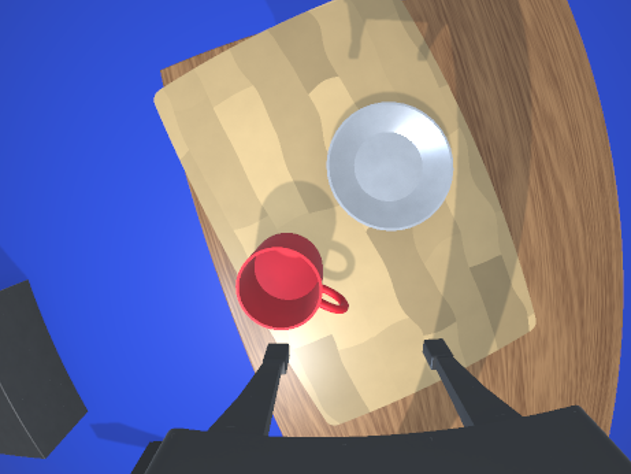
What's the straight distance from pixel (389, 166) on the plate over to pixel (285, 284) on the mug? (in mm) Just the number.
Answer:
195
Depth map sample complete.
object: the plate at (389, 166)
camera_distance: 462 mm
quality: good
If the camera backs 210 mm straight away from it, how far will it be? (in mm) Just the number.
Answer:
672
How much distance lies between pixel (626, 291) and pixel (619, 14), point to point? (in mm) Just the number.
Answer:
1281
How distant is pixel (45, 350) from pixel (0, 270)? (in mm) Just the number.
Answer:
453
